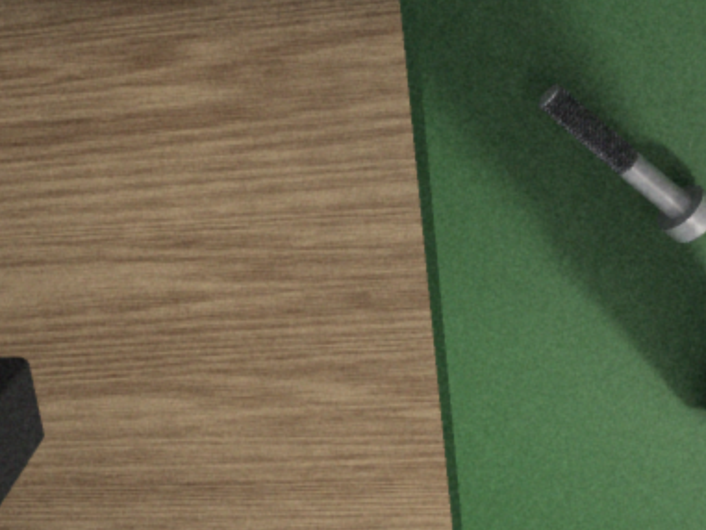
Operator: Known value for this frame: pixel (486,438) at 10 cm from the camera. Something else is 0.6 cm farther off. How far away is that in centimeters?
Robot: 10.6 cm
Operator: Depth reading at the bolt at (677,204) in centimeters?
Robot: 7.5 cm
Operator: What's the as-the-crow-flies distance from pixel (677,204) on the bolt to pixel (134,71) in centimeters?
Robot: 60.8 cm
